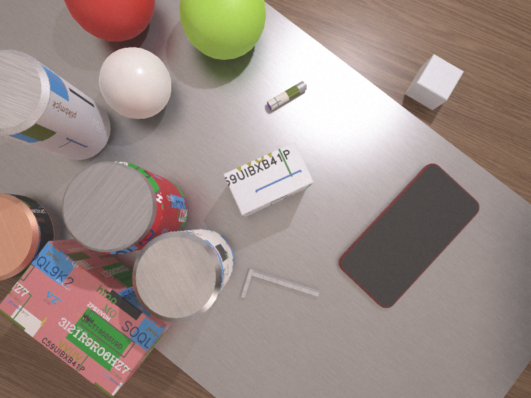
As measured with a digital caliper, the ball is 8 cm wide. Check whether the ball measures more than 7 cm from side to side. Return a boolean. True
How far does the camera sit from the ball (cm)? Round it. 43
